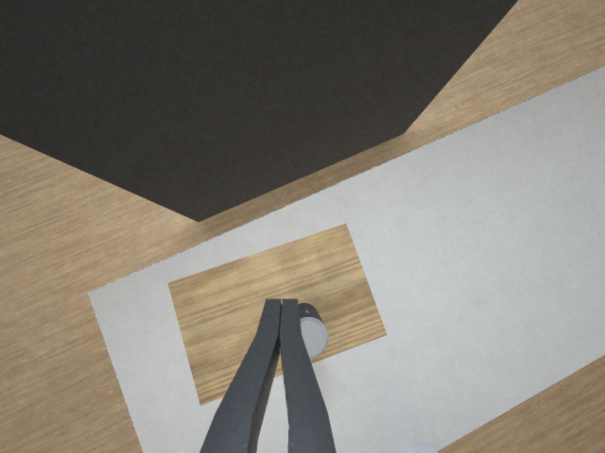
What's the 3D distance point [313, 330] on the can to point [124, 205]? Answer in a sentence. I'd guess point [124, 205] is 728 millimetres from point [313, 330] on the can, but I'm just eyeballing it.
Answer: The 3D distance between point [313, 330] on the can and point [124, 205] comes to 1443 millimetres.
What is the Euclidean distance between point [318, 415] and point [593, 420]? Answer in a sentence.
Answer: The segment joining point [318, 415] and point [593, 420] has a length of 2138 millimetres.
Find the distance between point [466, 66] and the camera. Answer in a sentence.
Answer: Point [466, 66] is at a depth of 1582 millimetres.
